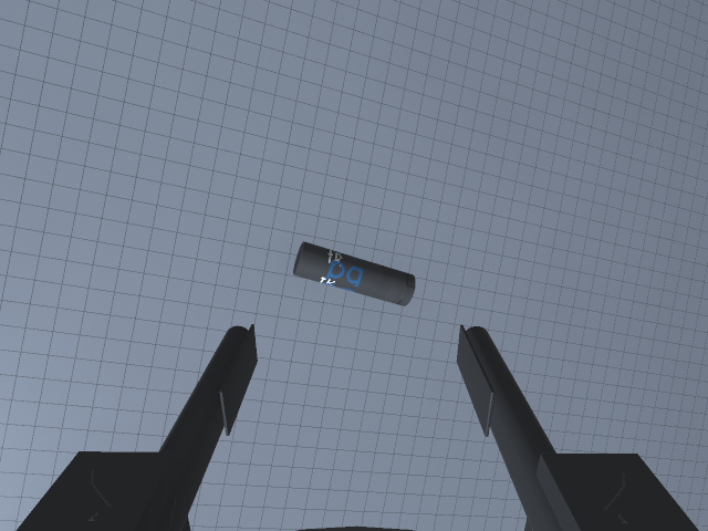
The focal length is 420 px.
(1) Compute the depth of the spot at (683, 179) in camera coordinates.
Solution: It's 223 millimeters away.
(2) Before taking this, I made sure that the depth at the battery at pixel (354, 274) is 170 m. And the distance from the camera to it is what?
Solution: I think there's been a mix-up: it looks like 168 millimeters, not 170 m.
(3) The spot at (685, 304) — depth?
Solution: The depth is 227 millimeters.
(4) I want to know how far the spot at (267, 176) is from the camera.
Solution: Approximately 172 millimeters.
